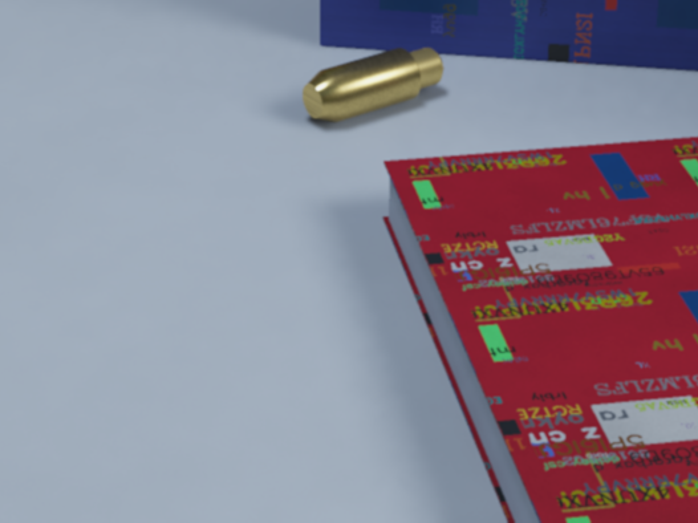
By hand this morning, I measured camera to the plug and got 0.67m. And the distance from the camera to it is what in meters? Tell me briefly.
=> According to the information above, 0.67m.
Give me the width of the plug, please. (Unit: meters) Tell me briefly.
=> 0.02m
